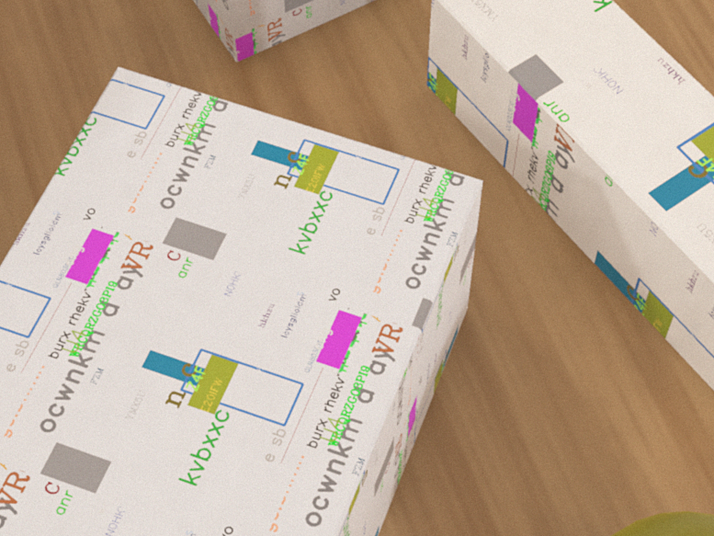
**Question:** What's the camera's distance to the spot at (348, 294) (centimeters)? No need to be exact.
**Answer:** Approx. 34 cm

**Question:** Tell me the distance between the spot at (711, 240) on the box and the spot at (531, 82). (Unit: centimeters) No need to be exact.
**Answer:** Approx. 7 cm

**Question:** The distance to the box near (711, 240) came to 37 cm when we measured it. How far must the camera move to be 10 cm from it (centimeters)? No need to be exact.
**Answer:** 27 cm

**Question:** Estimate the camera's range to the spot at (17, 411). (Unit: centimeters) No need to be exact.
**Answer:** Approx. 32 cm

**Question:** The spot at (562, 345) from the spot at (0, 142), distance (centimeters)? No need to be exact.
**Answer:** Approx. 17 cm

